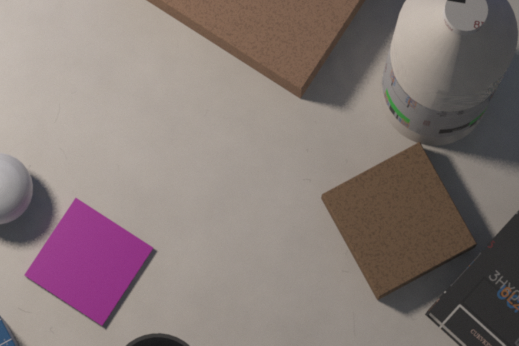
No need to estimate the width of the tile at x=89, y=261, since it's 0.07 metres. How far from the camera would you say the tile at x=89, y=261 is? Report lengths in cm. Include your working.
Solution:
Physical span = 7.0 cm (as stated)
Endpoints: (50, 236), (127, 286)
Span in the image = sqrt((127 - 50)^2 + (286 - 236)^2) = 92 px
Focal length: about 2640 px
Distance from the camera = focal length * physical span / span in the image = 2640 * 7.0 / 92 = 200.9 cm
